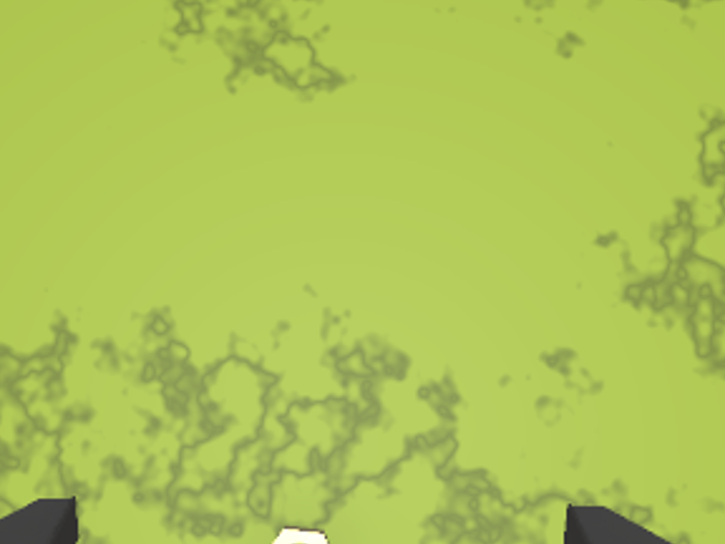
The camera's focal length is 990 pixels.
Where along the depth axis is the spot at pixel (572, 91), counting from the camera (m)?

0.205 m

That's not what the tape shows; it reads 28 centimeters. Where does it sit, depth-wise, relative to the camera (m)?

0.28 m

